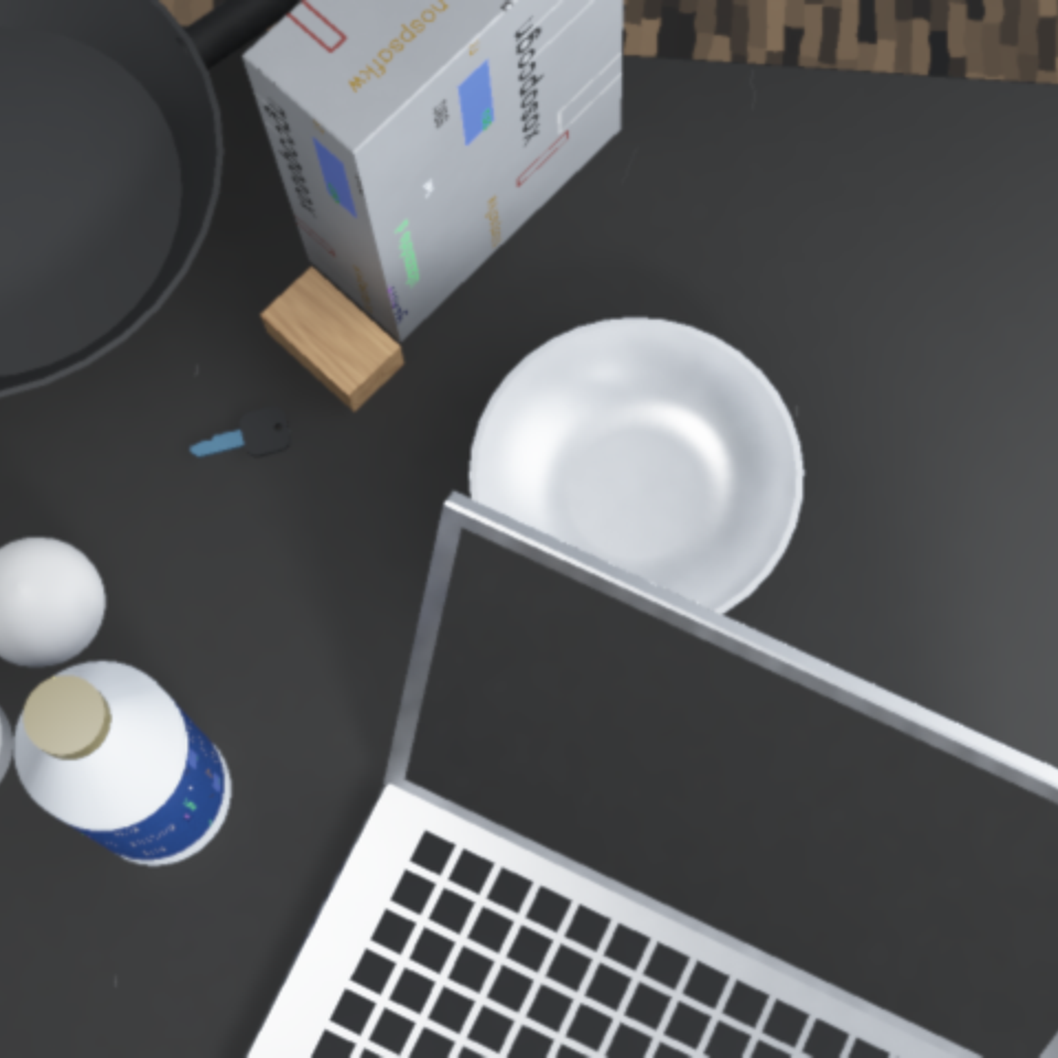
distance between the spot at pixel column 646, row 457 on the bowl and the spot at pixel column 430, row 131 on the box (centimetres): 20.5
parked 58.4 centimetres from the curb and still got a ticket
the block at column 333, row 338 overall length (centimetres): 6.3
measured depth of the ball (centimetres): 93.8
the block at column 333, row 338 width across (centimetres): 3.6
